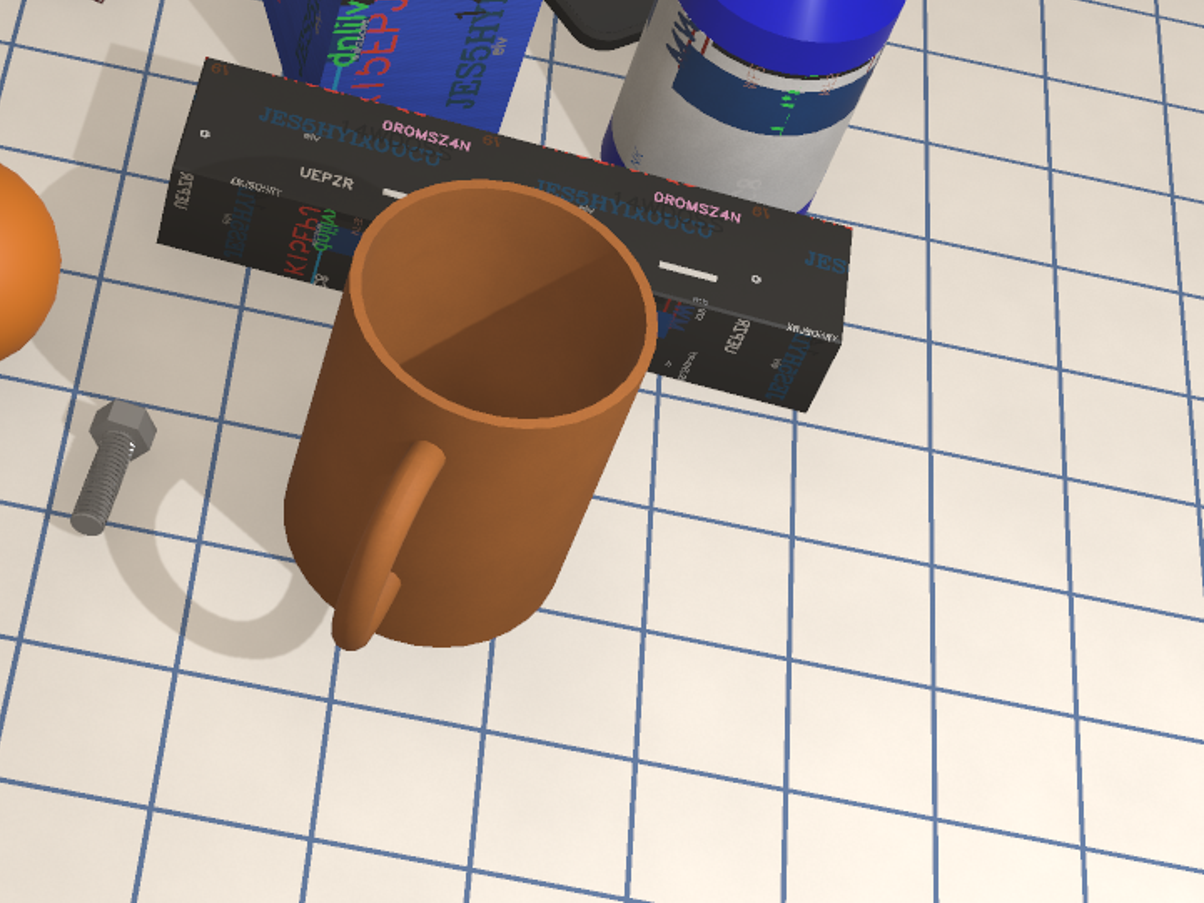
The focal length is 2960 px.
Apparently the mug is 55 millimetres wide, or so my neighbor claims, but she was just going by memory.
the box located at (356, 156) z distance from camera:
878 millimetres
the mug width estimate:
78 millimetres
